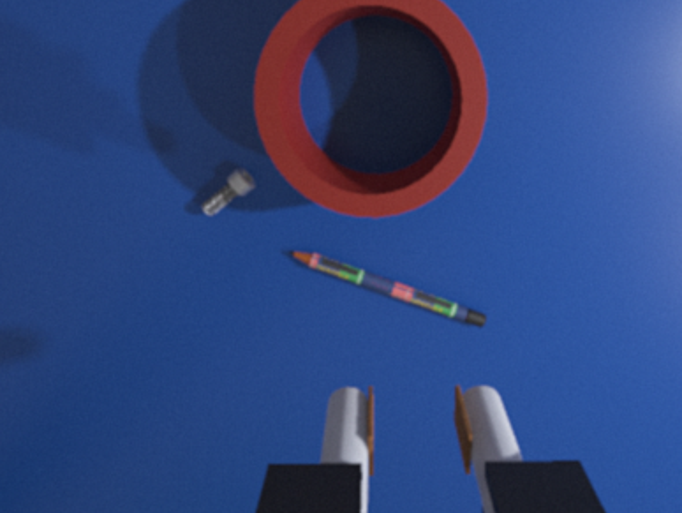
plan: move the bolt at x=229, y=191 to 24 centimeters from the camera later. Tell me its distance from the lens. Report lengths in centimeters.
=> 28.7 centimeters
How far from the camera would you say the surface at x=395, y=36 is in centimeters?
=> 26.2 centimeters
